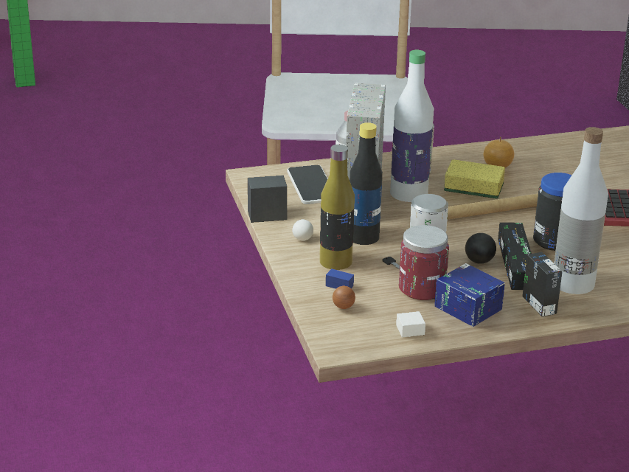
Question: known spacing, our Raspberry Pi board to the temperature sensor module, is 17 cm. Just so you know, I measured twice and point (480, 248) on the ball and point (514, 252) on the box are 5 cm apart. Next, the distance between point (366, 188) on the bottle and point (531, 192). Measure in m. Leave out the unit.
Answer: 0.35

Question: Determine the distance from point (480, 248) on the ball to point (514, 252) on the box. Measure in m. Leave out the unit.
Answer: 0.05

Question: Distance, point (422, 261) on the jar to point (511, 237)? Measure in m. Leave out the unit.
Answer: 0.2

